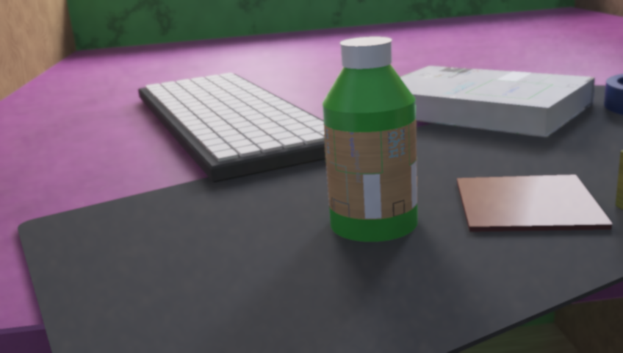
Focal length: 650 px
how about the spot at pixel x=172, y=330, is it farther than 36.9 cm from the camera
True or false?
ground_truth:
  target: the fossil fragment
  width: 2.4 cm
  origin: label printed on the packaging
false
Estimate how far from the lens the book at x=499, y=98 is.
~58.7 cm
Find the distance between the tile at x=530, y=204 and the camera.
~41.9 cm
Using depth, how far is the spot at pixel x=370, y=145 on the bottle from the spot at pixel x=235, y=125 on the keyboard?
~25.6 cm
